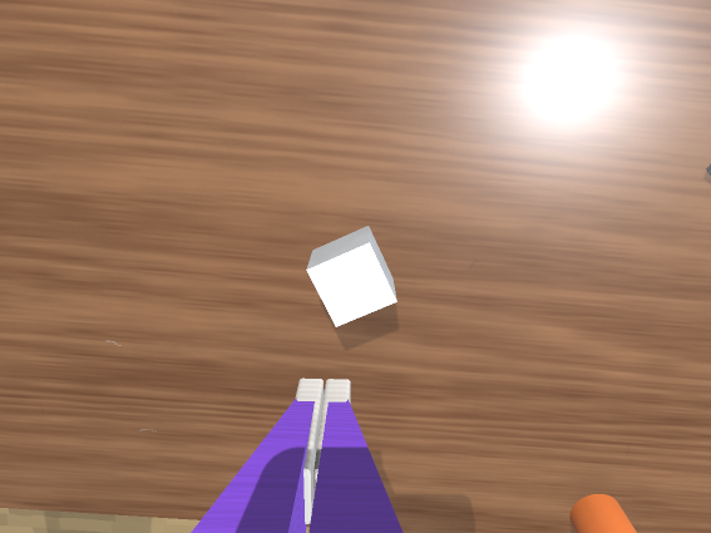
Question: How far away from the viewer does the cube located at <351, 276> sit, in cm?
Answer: 23.1 cm

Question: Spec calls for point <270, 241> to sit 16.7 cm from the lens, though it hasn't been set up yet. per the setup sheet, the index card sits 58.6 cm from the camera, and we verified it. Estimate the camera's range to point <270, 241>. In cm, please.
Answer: 26 cm

